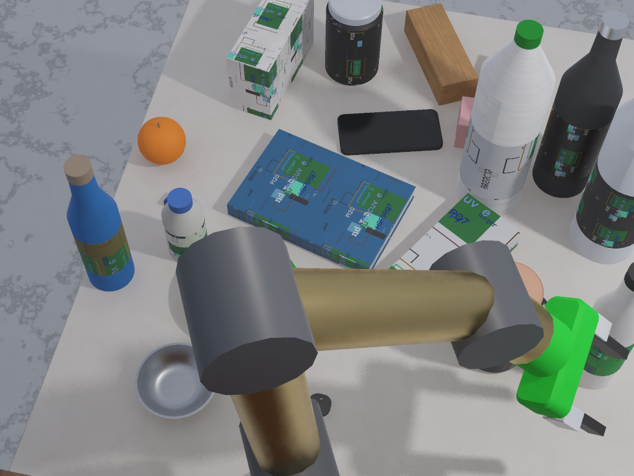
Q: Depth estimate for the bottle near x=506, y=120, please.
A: Measured from the camera, the bottle near x=506, y=120 is 47.1 inches away.
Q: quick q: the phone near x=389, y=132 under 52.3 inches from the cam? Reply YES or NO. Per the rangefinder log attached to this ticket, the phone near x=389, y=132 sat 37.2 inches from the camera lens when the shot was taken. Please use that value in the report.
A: YES
